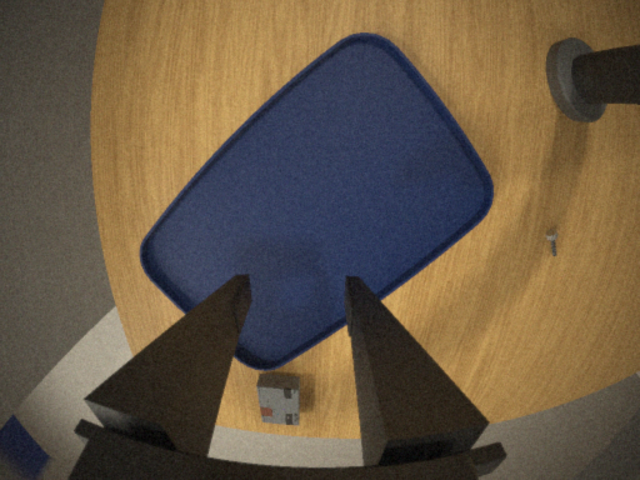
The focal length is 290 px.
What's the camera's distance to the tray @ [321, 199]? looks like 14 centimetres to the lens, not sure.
About 23.5 centimetres.
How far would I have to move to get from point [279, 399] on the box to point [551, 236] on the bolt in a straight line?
Estimated: 34.4 centimetres.
